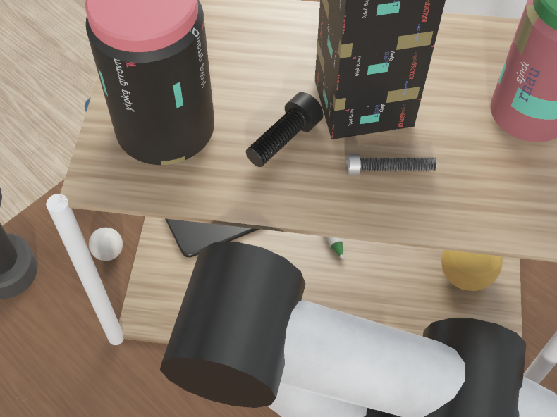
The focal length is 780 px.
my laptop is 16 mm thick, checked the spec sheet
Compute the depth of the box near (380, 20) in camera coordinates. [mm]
569 mm.
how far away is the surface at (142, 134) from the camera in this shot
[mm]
623 mm.
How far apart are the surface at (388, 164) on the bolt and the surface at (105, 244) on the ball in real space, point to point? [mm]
396 mm.
